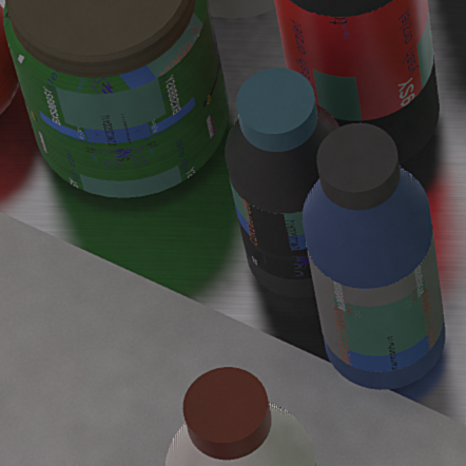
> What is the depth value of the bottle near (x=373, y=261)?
About 138 centimeters
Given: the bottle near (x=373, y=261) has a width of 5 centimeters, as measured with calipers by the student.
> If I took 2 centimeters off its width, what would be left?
3 centimeters
